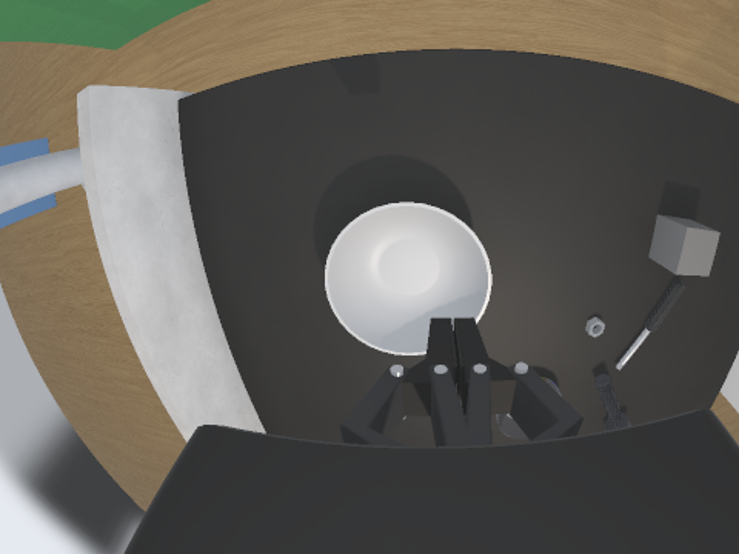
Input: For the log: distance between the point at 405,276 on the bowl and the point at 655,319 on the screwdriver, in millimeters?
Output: A straight line from the point at 405,276 on the bowl to the point at 655,319 on the screwdriver would be 302mm long.
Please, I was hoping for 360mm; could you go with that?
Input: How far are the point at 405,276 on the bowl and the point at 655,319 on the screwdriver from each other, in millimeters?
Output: From the point at 405,276 on the bowl to the point at 655,319 on the screwdriver it is 302mm.
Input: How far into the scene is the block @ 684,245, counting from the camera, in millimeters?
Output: In camera coordinates, the block @ 684,245 has a depth of 208mm.
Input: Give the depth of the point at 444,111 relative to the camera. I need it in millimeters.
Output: The camera is separated from the point at 444,111 by 255mm.
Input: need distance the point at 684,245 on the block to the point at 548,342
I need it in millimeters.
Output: The 3D distance between the point at 684,245 on the block and the point at 548,342 comes to 184mm.
